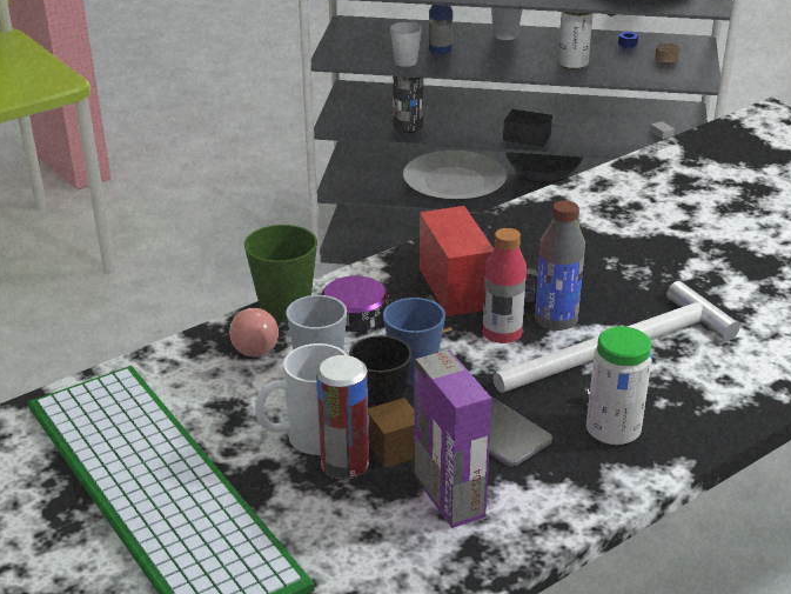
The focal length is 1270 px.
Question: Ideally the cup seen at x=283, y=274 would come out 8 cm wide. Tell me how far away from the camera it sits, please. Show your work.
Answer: Actual span ≈ 7.6 cm
Edges: (252, 273), (313, 273)
Apparent span = 313 − 252 = 61 px
Depth = focal length × actual span / apparent span = 1270 × 7.6 / 61 = 158.2 cm
